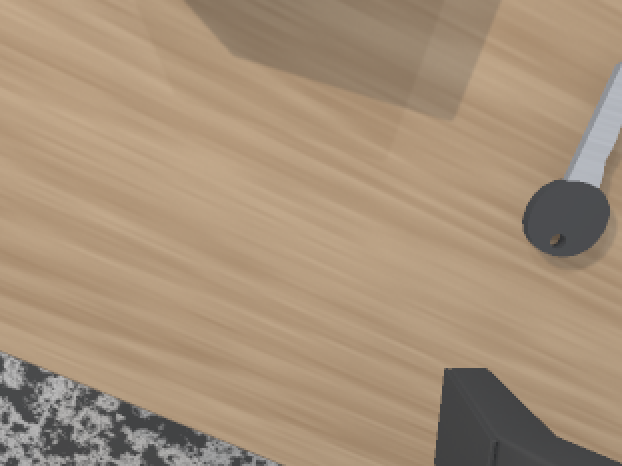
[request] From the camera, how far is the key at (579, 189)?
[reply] ~14.8 cm
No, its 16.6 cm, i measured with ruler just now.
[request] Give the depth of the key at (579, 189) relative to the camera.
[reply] 16.6 cm
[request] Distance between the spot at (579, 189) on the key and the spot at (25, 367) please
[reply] ~145.2 cm
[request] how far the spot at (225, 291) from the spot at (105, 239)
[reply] ~4.1 cm
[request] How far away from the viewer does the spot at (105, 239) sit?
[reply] ~16.7 cm
